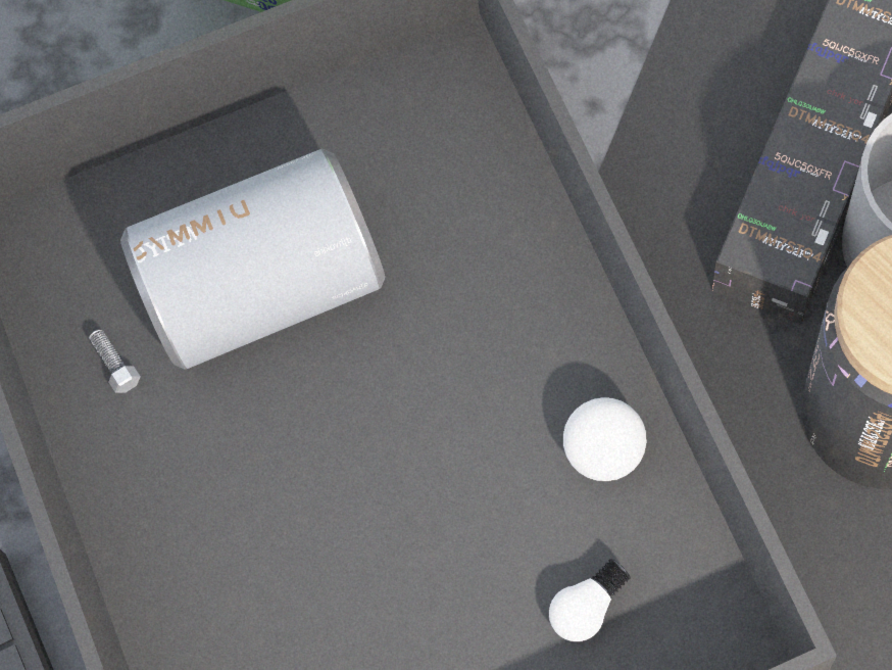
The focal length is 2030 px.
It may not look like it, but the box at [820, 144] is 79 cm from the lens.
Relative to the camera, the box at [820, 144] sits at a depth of 79 cm.
